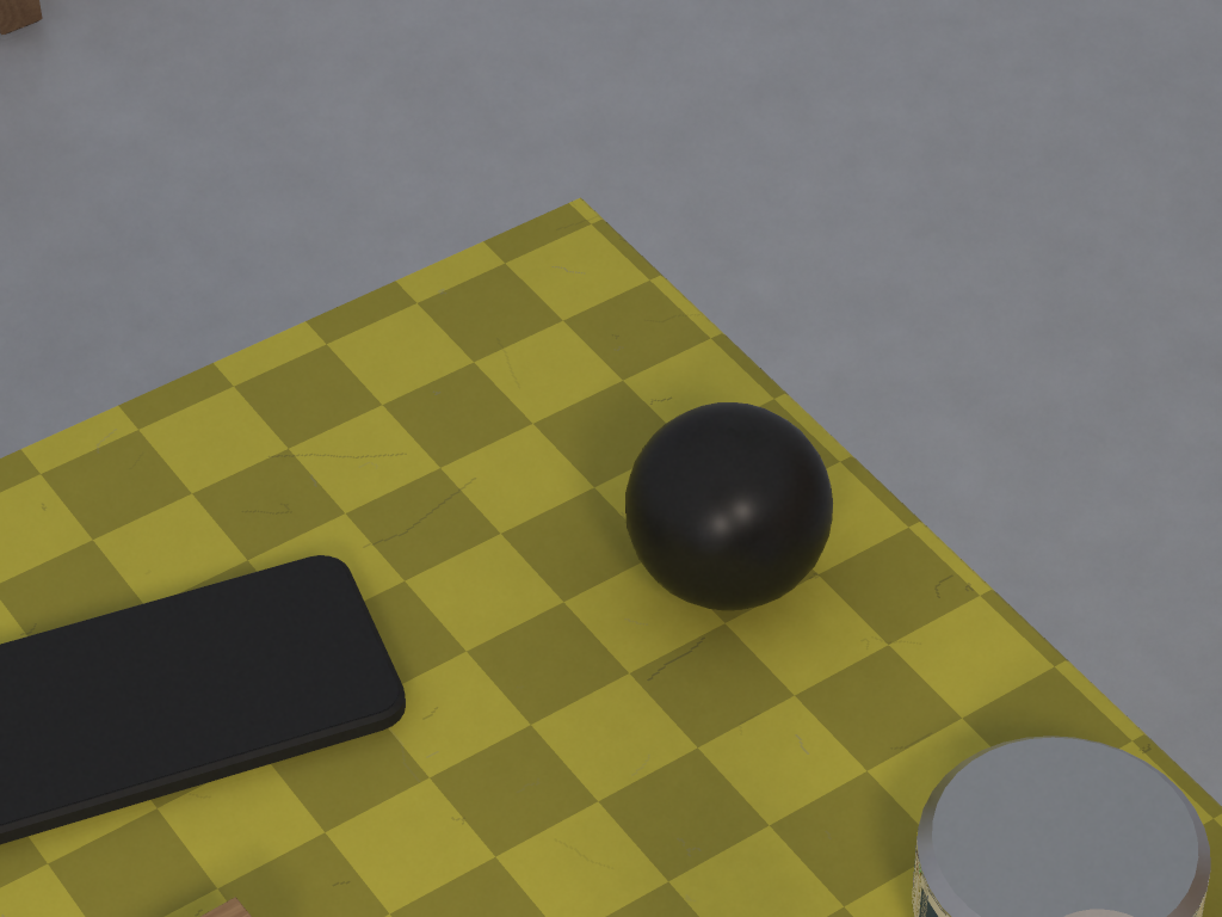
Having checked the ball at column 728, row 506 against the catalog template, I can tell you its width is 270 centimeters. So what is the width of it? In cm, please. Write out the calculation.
270 centimeters can't be right, so I'll go by the picture.
Distance from the camera ≈ 102.9 cm
Endpoints: (625, 506), (832, 506)
Size in the image = 832 - 625 = 207 px
Focal length ≈ 3250 px
Physical size = distance from the camera · size in the image / focal length = 102.9 · 207 / 3250 = 6.6 cm
